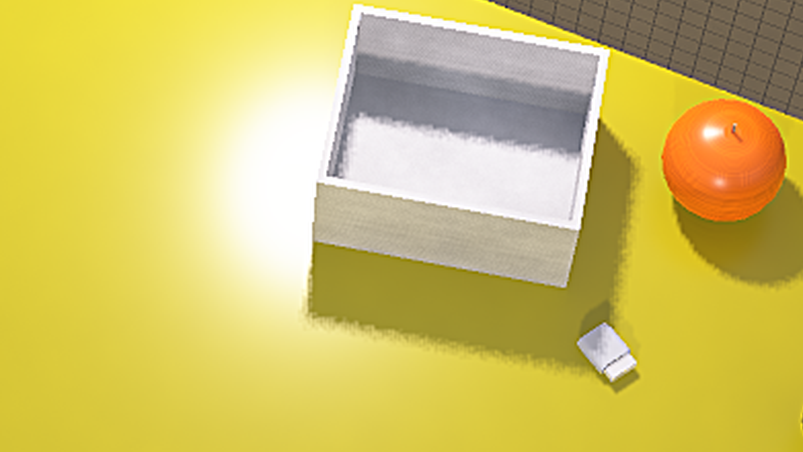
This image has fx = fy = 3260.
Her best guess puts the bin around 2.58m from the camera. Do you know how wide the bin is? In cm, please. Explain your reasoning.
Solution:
Depth ≈ 224.7 cm
Edge pixels: (329, 122), (588, 168)
Size in pixels = √((588 - 329)² + (168 - 122)²) = 263 px
Actual size = depth · size in pixels / focal length = 224.7 · 263 / 3260 = 18.1 cm
